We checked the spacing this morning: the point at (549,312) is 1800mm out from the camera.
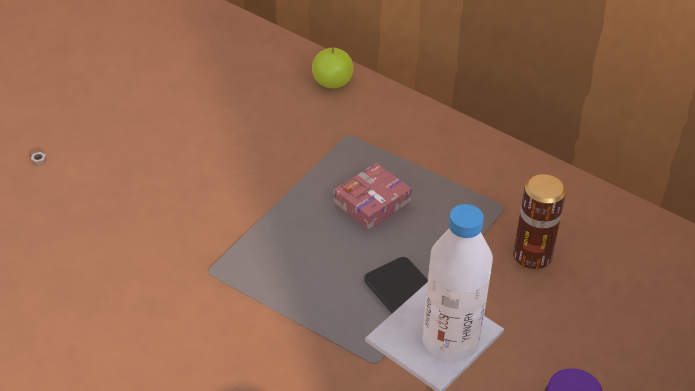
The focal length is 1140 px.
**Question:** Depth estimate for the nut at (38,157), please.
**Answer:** The depth is 2030mm.

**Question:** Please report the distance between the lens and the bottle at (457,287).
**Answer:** 1266mm from the camera.

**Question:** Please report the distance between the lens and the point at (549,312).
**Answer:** 1800mm, going by the figure you gave.

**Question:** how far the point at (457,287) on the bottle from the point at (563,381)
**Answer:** I get 374mm.

